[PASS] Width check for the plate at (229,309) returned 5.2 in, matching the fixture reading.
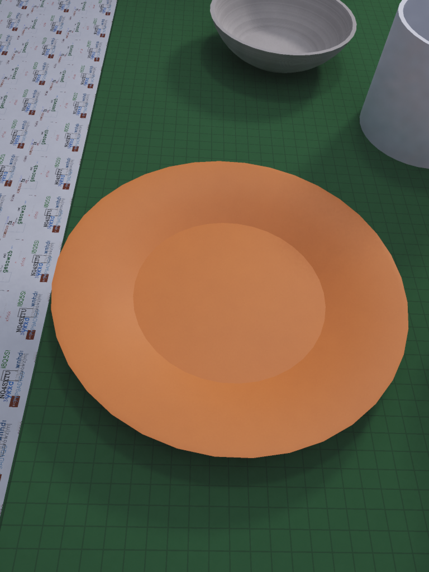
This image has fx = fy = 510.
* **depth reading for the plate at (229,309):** 7.9 in
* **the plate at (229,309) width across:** 5.2 in
